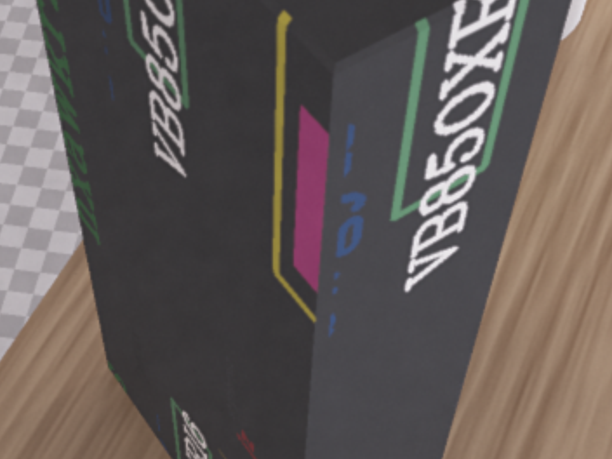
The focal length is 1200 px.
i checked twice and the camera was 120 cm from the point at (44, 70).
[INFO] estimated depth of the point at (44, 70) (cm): 120
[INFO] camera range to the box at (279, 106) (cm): 16.3
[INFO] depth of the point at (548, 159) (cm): 41
